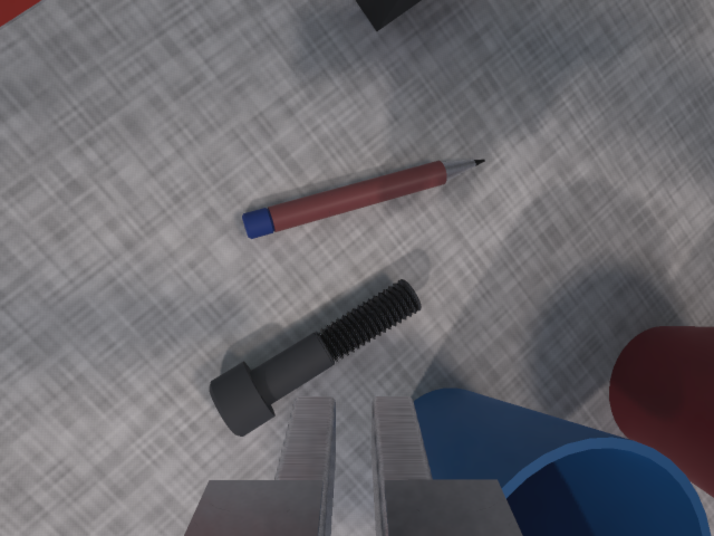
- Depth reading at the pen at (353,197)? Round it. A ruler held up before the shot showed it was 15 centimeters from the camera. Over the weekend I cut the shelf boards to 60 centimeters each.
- 15 centimeters
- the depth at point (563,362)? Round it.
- 18 centimeters
